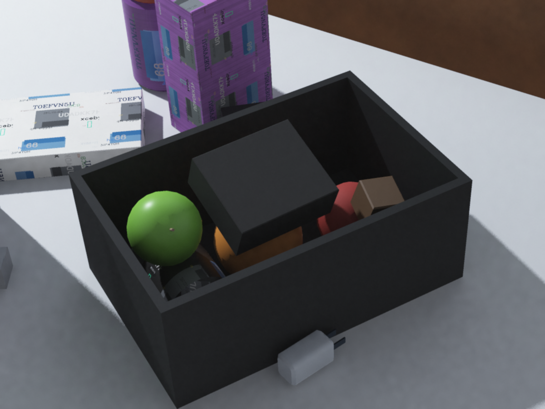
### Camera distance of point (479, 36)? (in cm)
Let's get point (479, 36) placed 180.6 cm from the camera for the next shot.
132.2

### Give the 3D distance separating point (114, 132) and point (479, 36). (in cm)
47.2

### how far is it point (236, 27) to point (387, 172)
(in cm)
21.9

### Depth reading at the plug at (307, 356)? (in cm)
92.2

